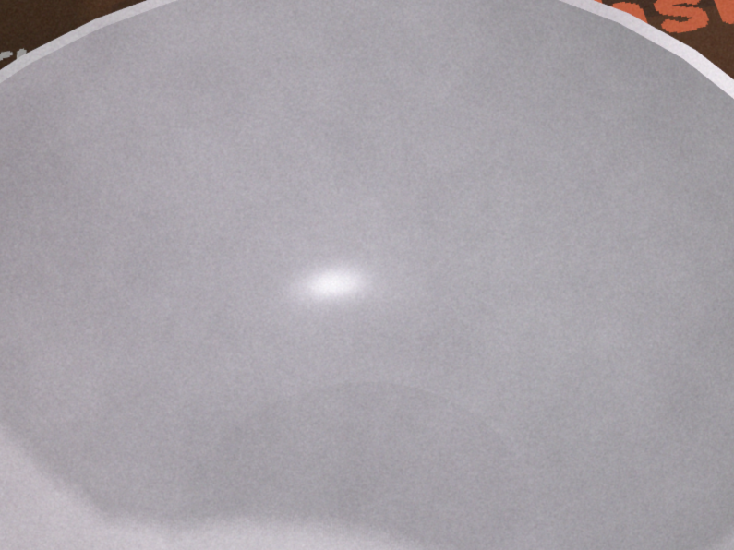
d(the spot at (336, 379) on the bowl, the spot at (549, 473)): 1.9 inches.
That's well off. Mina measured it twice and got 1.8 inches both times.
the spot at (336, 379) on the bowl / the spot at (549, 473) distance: 1.8 inches.
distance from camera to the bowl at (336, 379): 11.5 inches.
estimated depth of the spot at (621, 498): 10.3 inches.
